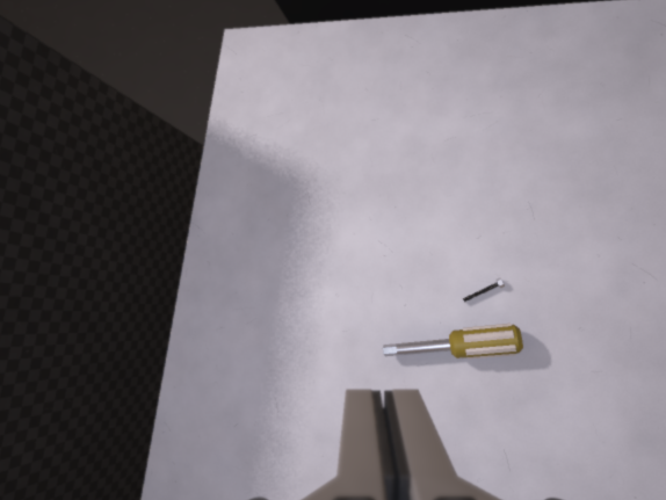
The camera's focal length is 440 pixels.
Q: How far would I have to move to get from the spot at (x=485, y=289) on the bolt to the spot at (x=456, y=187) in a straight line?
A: Around 3.1 in, point to point.
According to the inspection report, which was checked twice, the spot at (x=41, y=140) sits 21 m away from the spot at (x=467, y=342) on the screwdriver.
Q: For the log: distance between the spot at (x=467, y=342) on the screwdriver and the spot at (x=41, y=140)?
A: I think there's been a mix-up: it looks like 21.1 in, not 21 m.
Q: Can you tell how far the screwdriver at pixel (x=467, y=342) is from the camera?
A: Around 11.6 in.
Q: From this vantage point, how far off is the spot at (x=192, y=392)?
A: Approximately 14.8 in.
